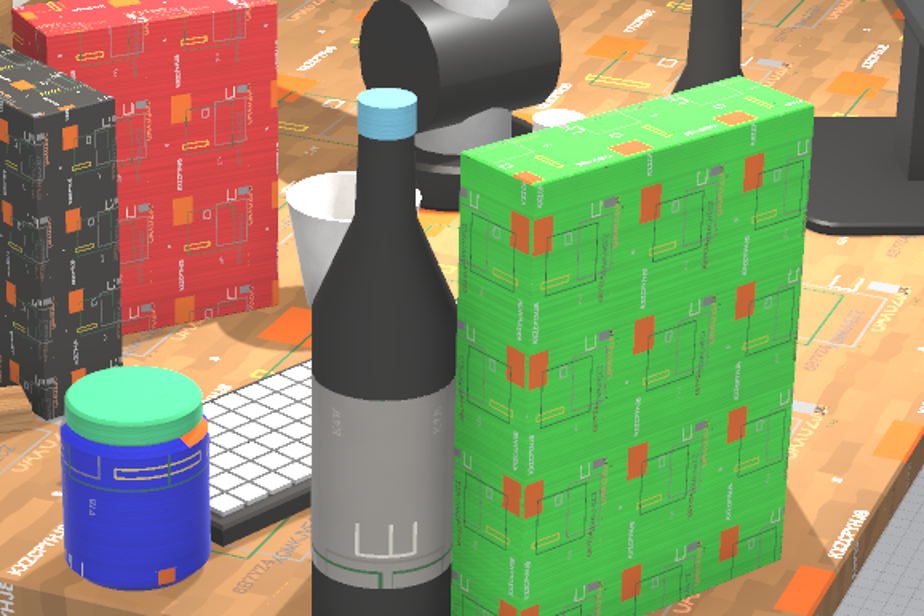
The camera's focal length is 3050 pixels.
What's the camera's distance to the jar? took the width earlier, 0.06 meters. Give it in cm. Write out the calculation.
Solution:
Real size = 6.0 cm (given)
Endpoints: (62, 480), (207, 477)
Size in the image = √((207 − 62)² + (480 − 477)²) = 145 px
Distance from the camera = focal length × real size / size in the image = 3050 × 6.0 / 145 = 126.2 cm
